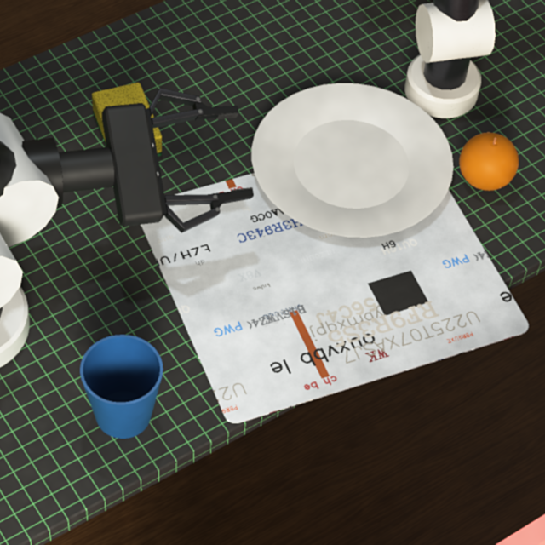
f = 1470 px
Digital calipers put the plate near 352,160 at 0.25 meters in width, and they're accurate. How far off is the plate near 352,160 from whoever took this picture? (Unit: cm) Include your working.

Actual size = 25.0 cm, as given
Endpoints: (252, 160), (452, 160)
Size in the image = 452 - 252 = 200 px
Distance = focal length · actual size / size in the image = 1470 · 25.0 / 200 = 183.8 cm
